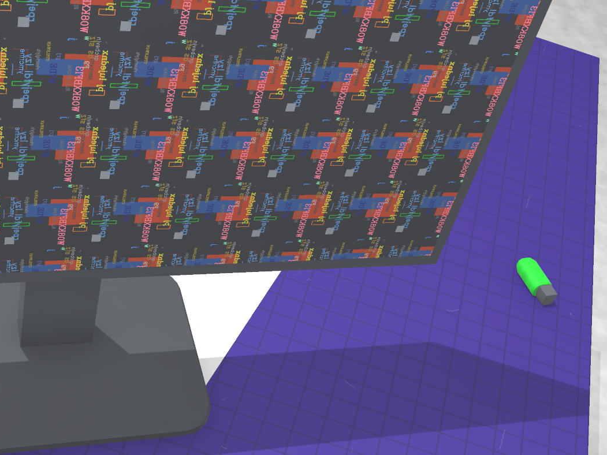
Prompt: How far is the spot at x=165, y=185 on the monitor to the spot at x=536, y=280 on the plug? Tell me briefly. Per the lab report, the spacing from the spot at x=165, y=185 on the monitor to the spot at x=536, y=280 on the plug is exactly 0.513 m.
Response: From what you told me, 0.513 m.

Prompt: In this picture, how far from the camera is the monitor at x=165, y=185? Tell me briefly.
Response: 0.881 m from the camera.

